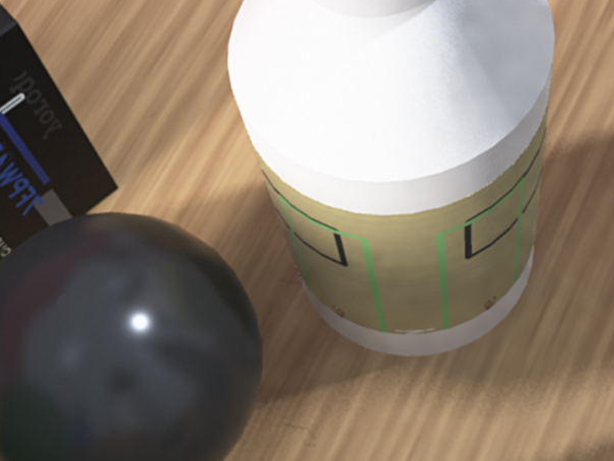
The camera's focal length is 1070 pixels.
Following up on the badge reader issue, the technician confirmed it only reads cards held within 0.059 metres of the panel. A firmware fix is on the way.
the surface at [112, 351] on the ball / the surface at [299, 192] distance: 0.048 metres
